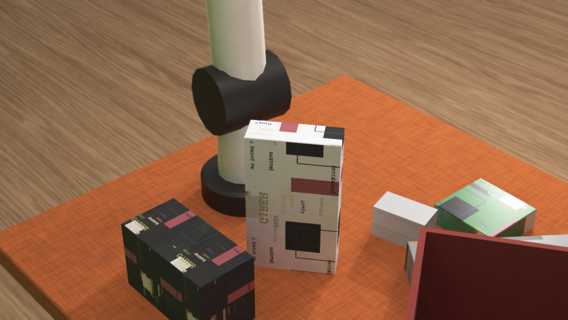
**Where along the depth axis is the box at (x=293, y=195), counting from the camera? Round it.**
87 centimeters

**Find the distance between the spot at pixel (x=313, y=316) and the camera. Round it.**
87 centimeters

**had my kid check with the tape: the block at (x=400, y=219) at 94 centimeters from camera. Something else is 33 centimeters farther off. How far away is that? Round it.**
127 centimeters

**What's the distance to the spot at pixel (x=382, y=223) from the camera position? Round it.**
96 centimeters

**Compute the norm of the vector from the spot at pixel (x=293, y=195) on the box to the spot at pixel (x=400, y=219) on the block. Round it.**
14 centimeters

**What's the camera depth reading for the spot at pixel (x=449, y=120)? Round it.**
289 centimeters

